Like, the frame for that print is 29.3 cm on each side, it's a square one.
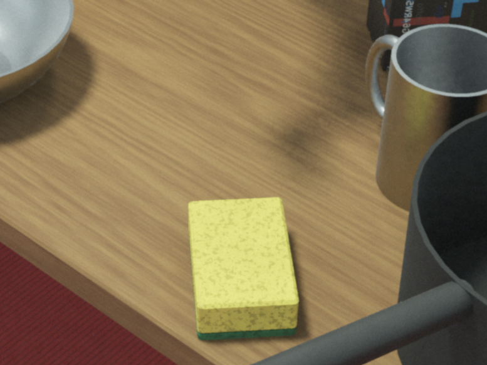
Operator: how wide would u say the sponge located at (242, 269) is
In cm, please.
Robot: 6.4
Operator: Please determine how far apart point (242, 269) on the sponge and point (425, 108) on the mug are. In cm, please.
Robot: 16.1
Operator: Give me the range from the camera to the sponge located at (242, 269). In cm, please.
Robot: 75.9
